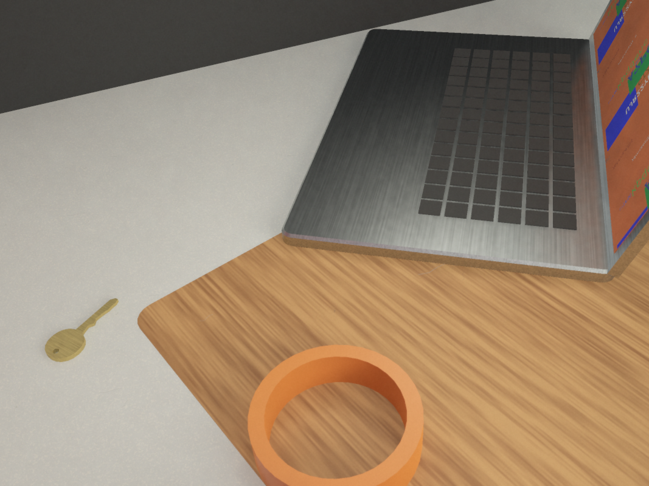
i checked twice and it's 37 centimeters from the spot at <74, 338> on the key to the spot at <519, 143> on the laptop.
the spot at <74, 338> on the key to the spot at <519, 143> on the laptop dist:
37 centimeters
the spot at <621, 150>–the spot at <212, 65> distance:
42.3 centimeters
